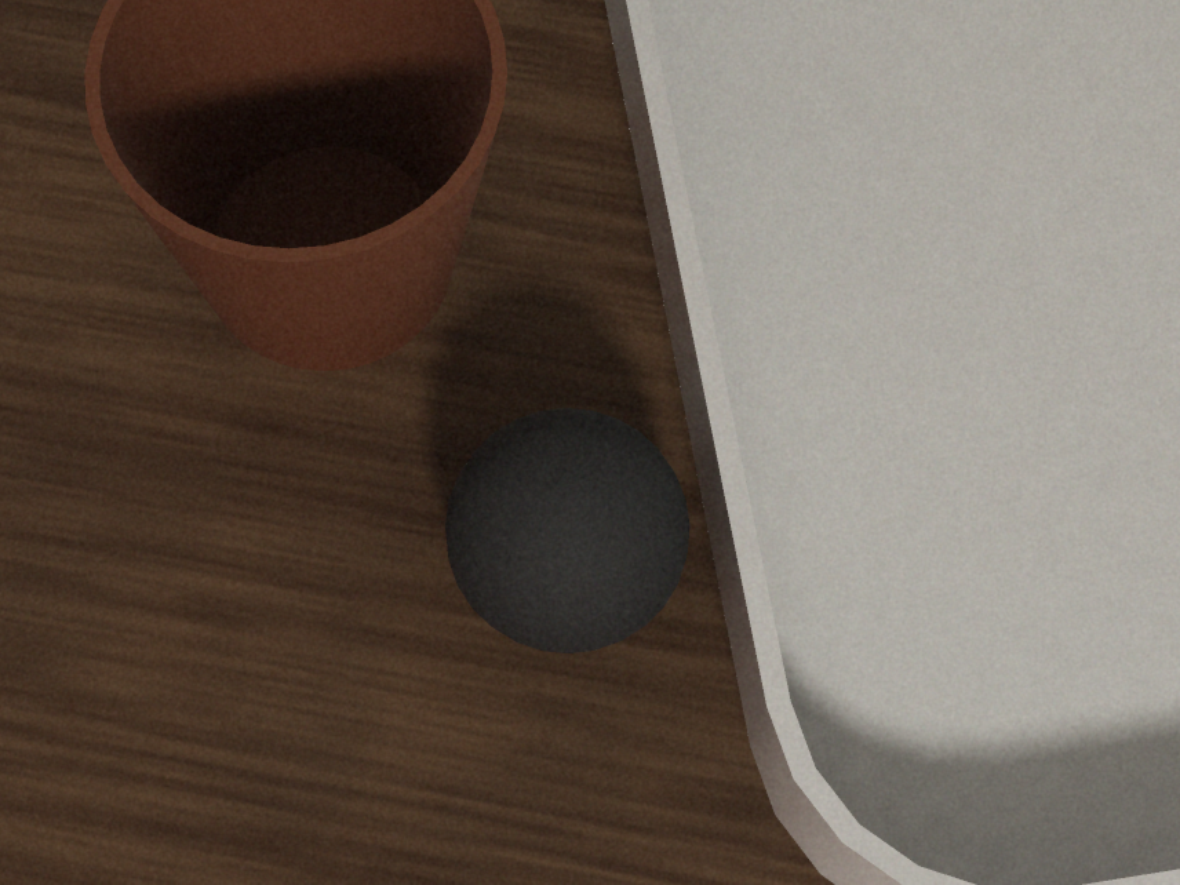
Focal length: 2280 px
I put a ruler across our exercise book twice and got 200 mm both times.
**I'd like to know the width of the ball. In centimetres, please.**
roughly 5.1 cm

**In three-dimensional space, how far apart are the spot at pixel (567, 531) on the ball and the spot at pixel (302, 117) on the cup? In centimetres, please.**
roughly 13.4 cm

